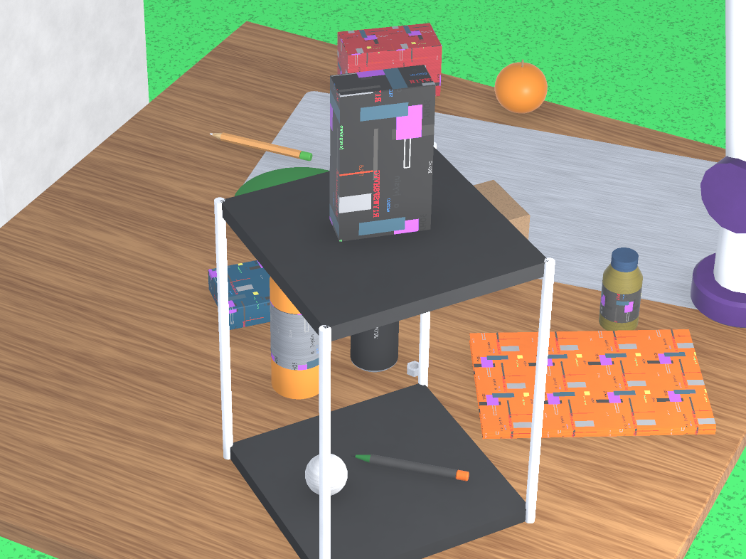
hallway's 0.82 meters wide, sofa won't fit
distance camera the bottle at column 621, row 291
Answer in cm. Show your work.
Actual size ≈ 9.8 cm
Edge pixels: (617, 330), (625, 247)
Size in pixels = √((625 − 617)² + (330 − 247)²) = 83 px
Focal length ≈ 2050 px
Distance from the camera = focal length × actual size / size in pixels = 2050 × 9.8 / 83 = 242.0 cm
